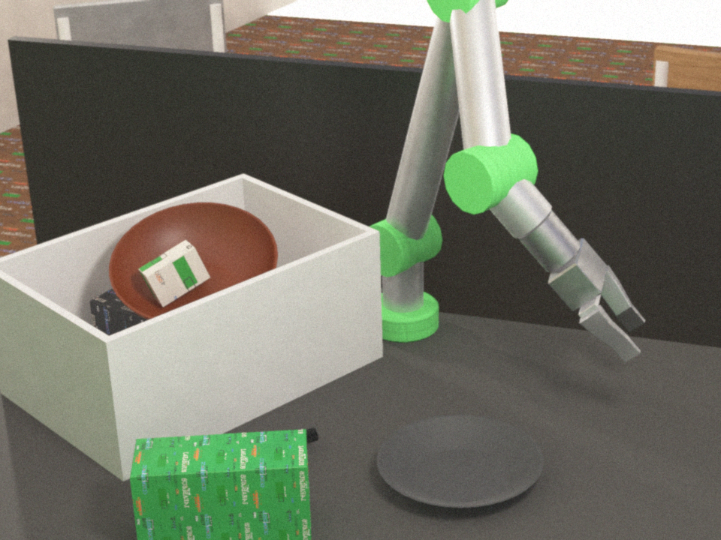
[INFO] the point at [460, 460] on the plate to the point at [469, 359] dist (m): 0.23
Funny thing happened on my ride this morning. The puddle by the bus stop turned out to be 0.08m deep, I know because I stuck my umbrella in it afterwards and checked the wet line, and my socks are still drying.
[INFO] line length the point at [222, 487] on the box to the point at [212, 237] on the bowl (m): 0.43
